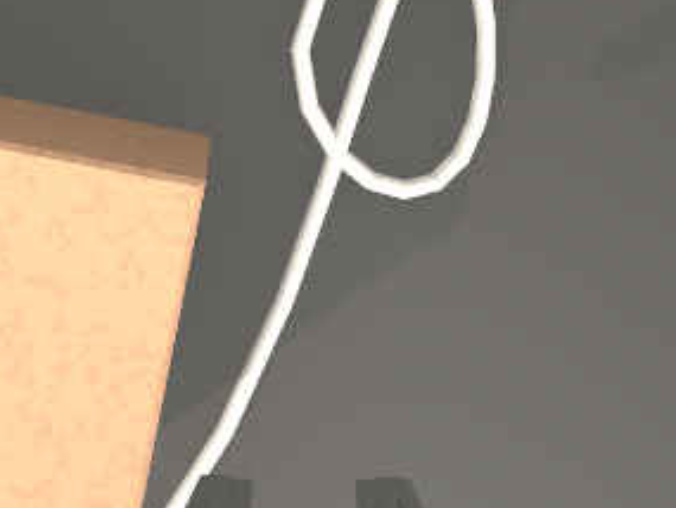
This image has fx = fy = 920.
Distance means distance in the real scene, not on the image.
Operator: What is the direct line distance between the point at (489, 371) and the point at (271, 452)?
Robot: 40 mm
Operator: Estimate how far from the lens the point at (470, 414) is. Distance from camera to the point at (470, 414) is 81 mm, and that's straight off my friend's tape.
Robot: 81 mm
